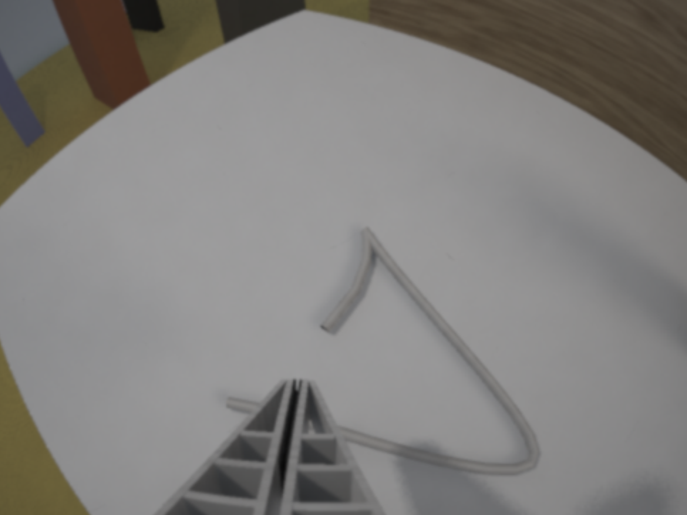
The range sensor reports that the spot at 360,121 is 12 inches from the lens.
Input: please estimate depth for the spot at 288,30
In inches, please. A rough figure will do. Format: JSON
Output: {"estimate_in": 17}
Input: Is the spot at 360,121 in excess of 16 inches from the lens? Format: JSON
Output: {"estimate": false}
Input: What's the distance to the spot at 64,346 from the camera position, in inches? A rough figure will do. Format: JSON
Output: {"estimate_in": 7}
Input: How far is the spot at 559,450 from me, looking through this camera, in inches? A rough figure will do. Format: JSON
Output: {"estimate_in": 6}
